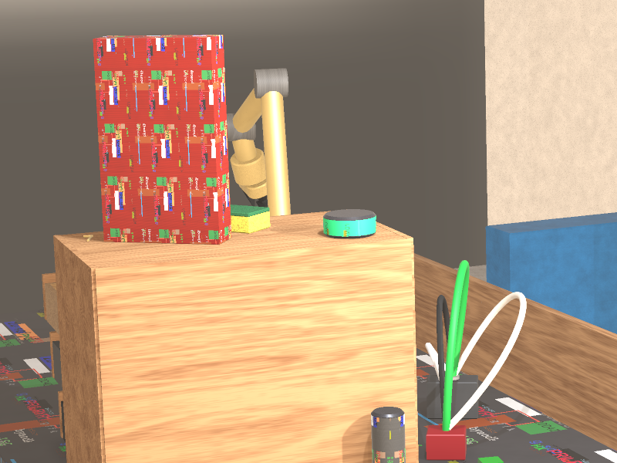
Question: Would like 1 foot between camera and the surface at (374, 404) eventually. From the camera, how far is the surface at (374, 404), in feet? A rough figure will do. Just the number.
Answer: 9

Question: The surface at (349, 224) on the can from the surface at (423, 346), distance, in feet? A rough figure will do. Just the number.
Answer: 4

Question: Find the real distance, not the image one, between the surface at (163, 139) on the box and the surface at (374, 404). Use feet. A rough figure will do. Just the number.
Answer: 2

